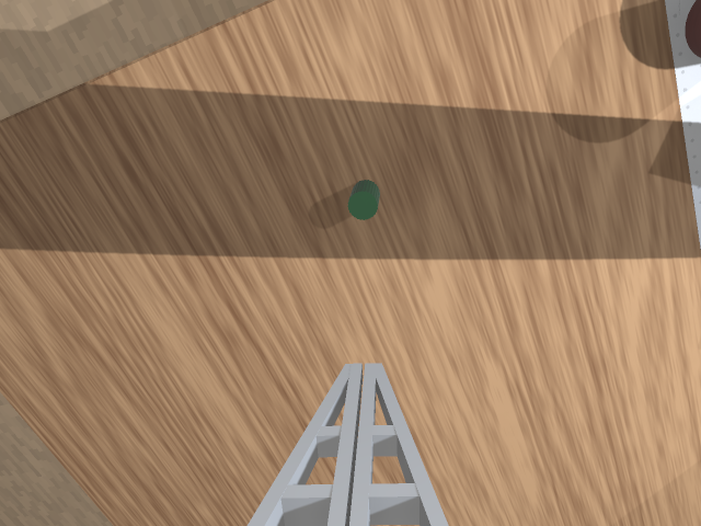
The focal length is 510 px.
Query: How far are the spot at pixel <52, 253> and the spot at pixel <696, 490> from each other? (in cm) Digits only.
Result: 64.4
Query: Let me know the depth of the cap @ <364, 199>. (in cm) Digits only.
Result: 36.6
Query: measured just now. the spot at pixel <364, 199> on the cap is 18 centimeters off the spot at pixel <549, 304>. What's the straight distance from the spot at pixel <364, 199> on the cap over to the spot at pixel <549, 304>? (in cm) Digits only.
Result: 18
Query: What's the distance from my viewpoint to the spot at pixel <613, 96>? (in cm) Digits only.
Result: 33.7
